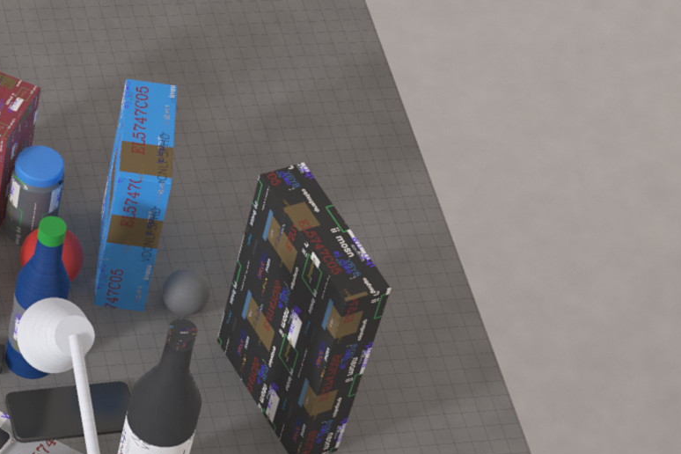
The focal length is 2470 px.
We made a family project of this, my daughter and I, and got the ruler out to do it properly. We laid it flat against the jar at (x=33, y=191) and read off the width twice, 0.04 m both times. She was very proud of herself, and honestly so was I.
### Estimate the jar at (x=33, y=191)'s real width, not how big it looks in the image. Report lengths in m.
0.04 m wide.

